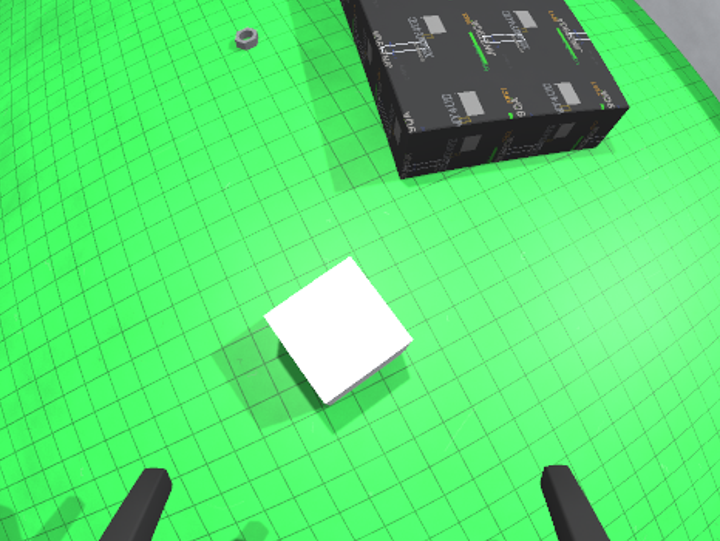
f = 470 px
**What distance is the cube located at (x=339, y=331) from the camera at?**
Roughly 0.213 m

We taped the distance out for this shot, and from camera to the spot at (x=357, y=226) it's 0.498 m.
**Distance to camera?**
0.498 m

